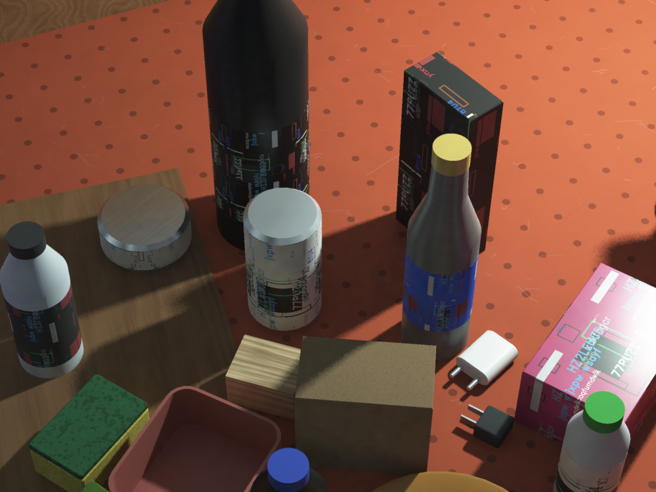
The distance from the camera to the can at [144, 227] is 1.34 m.
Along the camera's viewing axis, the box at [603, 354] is 1.206 m out.
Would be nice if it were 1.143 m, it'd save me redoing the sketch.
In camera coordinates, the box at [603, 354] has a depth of 1.206 m.
